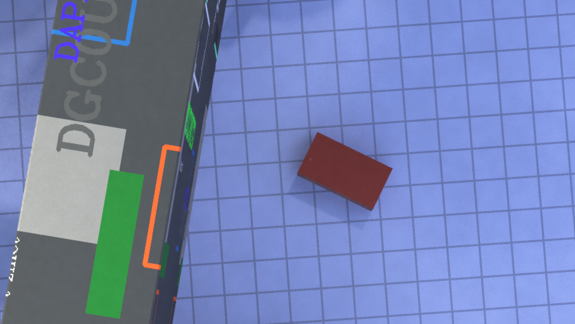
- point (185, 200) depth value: 37.8 inches
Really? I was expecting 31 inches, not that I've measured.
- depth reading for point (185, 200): 37.8 inches
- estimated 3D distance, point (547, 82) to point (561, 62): 0.5 inches
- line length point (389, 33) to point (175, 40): 8.8 inches
